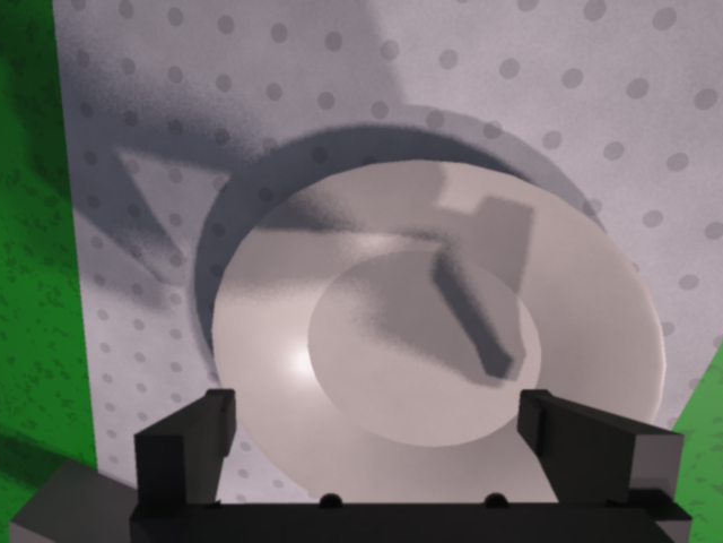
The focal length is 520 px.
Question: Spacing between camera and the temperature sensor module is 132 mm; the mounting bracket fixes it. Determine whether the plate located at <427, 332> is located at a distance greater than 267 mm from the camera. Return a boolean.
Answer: False

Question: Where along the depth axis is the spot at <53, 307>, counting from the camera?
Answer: Its depth is about 216 mm.

